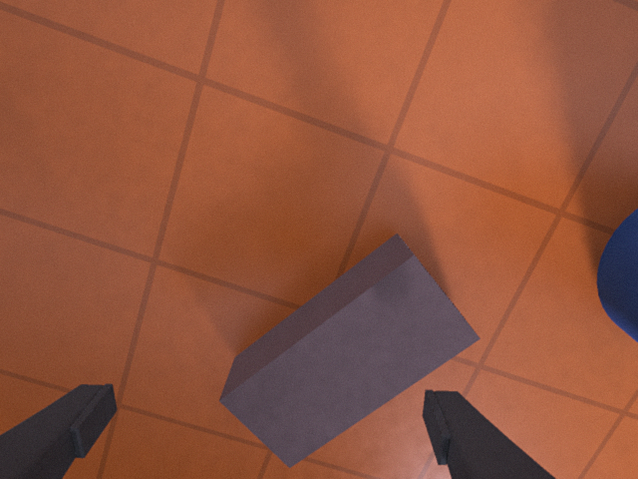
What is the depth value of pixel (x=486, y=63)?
0.112m
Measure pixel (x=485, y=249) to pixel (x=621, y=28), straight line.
0.071m
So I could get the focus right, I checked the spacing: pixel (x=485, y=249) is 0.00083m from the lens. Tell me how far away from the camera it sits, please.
About 0.126m, going by the photo. Is 0.00083m a typo?
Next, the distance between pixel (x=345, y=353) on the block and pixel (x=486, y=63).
0.091m
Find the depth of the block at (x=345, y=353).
0.111m
